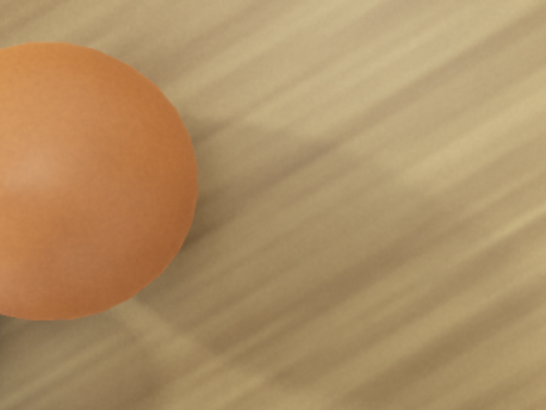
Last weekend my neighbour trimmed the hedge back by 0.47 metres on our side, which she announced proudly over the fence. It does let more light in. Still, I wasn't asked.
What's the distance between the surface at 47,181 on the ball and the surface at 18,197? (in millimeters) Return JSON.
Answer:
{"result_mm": 4}
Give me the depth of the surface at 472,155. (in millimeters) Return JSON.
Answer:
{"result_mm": 127}
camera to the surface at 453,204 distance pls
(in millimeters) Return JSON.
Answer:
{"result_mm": 128}
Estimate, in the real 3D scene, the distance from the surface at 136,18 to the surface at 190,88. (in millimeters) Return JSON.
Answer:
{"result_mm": 15}
